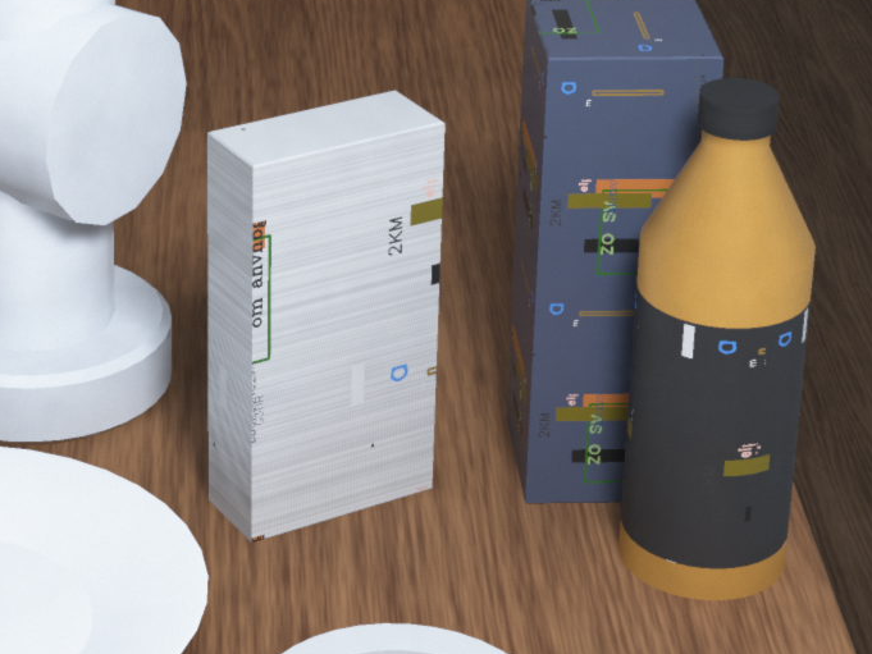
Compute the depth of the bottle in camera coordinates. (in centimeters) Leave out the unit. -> 103.8
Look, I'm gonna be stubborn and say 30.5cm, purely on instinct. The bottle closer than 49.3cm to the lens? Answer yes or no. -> No.
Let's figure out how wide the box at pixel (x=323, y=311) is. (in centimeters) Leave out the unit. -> 9.7
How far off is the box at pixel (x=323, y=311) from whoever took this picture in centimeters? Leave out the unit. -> 109.2
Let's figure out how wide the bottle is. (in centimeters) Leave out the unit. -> 6.6
